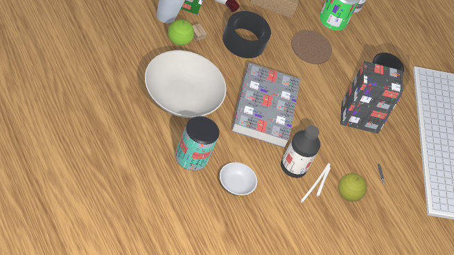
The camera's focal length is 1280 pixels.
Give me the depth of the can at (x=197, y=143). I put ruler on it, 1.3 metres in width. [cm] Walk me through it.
1.3 metres can't be right, so I'll go by the picture.
Physical span ~ 7.2 cm
Edge pixels: (182, 136), (212, 150)
Span in pixels = sqrt((212 - 182)**2 + (150 - 136)**2) = 33 px
Depth = focal length * physical span / span in pixels = 1280 * 7.2 / 33 = 279.3 cm
